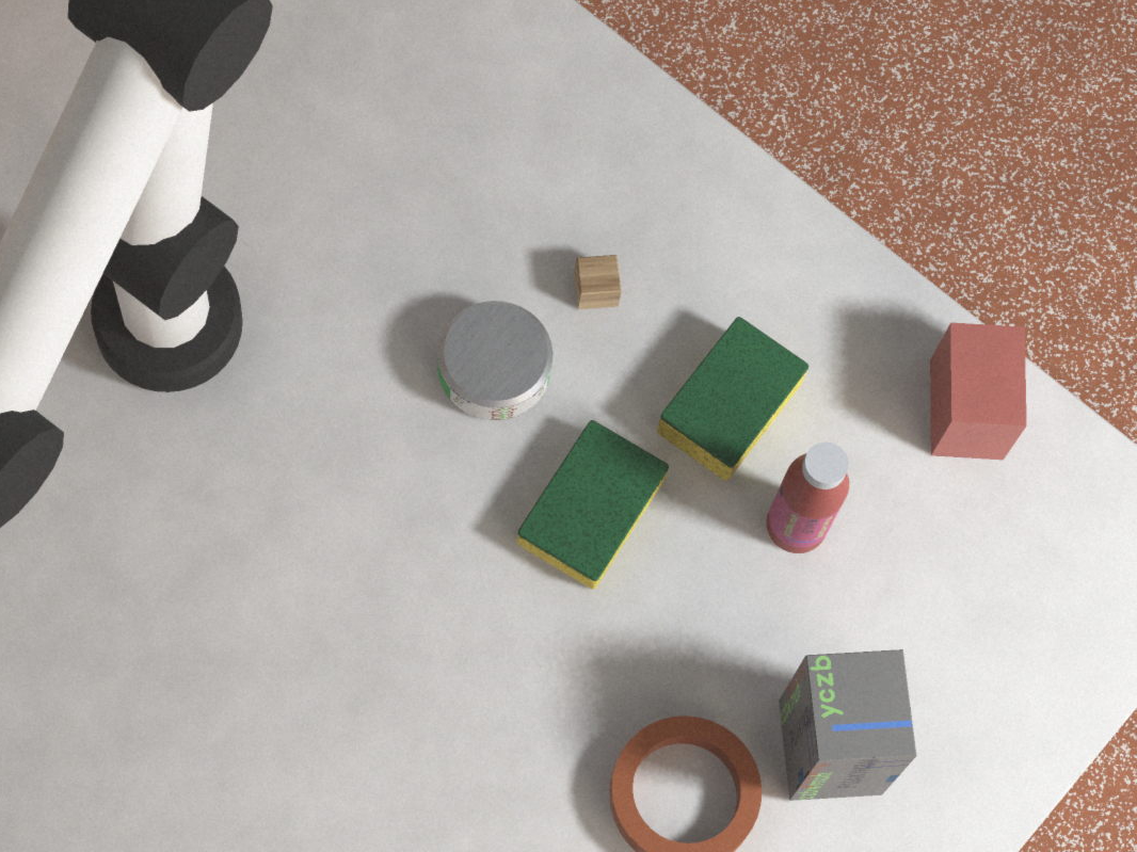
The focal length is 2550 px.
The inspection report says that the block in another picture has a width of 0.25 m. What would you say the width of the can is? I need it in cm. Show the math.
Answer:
Depth ≈ 188.4 cm
Edges: (438, 360), (551, 360)
Span in pixels = 551 − 438 = 113 px
Real span = depth × span in pixels ÷ focal length = 188.4 × 113 ÷ 2550 = 8.3 cm
